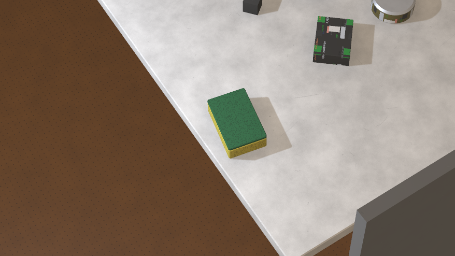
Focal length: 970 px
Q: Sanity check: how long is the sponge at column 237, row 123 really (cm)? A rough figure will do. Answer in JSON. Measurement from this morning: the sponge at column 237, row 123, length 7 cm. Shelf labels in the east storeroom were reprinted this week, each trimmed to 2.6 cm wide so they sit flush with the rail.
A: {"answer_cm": 7}
